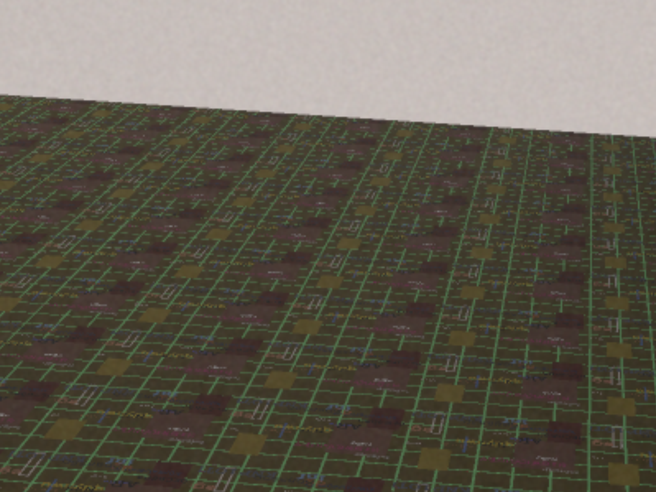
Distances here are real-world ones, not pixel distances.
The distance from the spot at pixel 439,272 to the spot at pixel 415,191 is 0.65 metres.
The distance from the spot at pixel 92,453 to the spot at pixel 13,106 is 2.48 metres.
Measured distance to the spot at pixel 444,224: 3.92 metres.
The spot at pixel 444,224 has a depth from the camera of 3.92 metres.
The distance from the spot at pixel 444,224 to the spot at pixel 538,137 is 0.99 metres.
